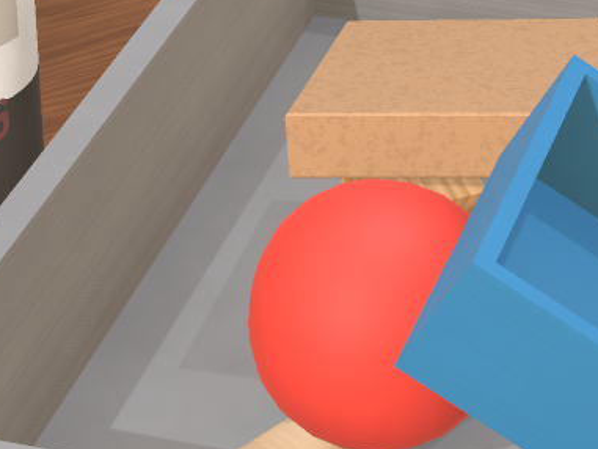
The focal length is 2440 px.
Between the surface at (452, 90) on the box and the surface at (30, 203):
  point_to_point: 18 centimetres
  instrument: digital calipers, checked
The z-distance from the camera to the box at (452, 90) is 99.2 centimetres.
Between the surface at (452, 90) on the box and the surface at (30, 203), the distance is 18 centimetres.
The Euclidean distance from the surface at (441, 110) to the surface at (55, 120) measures 29.3 centimetres.
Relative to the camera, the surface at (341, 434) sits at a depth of 87.6 centimetres.
